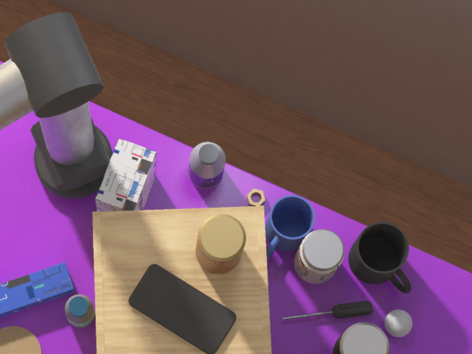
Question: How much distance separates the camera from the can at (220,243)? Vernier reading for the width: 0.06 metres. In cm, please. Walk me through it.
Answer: Actual size ≈ 6.0 cm (from the question)
Endpoints: (197, 236), (242, 251)
Size in pixels = √((242 - 197)² + (251 - 236)²) = 47 px
Focal length ≈ 1720 px
Distance = focal length × actual size / size in pixels = 1720 × 6.0 / 47 = 219.6 cm
